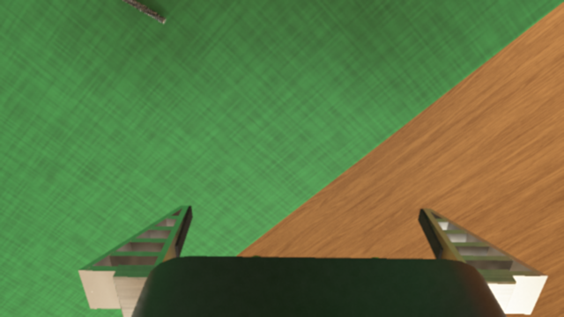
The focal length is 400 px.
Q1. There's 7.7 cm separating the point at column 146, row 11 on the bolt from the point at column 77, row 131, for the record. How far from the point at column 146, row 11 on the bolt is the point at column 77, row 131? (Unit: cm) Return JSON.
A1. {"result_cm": 7.7}

